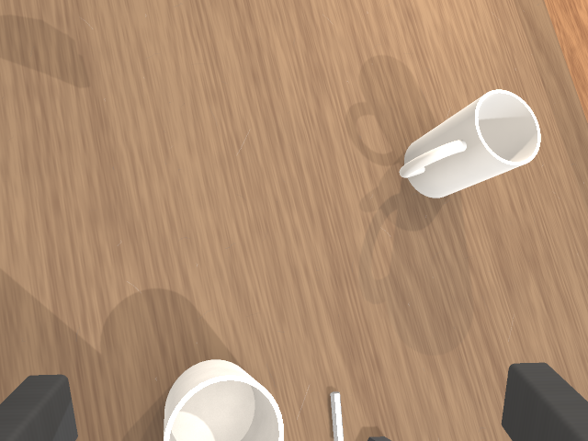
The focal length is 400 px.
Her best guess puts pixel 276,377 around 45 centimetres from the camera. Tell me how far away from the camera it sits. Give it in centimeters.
Pixel 276,377 sits about 33.4 cm away.

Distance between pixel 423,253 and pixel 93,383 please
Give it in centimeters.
The distance is about 30.7 cm.

